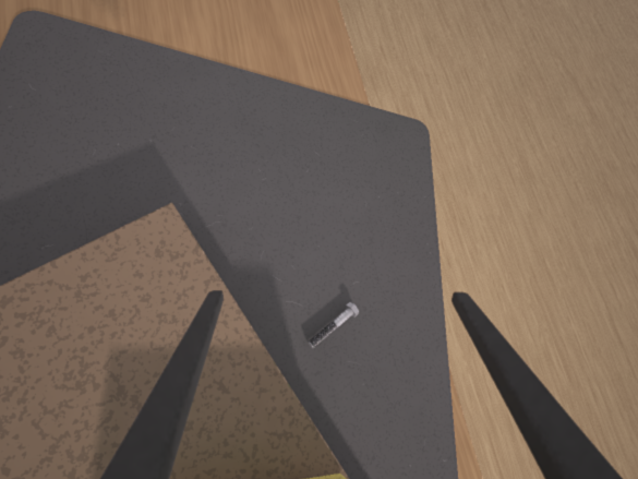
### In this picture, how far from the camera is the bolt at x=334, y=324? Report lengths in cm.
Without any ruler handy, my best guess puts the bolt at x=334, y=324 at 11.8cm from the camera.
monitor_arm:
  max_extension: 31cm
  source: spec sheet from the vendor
approx. 20.7cm

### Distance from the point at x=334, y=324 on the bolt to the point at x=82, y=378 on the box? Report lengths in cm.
approx. 12.7cm

